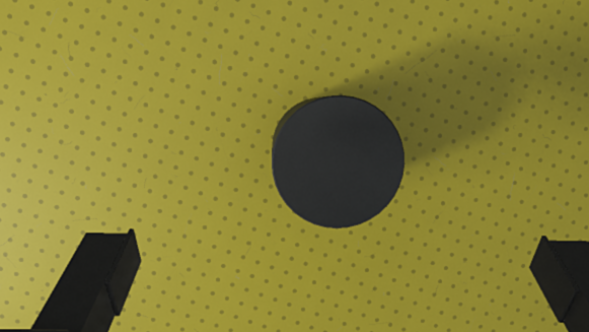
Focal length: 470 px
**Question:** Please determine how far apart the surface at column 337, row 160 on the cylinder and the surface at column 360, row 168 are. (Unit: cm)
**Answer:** Roughly 0.9 centimeters.

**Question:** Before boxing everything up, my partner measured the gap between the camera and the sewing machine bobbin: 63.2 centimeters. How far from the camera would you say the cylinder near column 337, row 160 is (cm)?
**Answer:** Roughly 17.7 centimeters.

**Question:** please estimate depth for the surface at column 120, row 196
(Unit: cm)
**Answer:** Roughly 24.3 centimeters.

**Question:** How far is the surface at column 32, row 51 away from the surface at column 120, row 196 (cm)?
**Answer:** Roughly 8.2 centimeters.

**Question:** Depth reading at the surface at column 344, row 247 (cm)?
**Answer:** Roughly 25.2 centimeters.

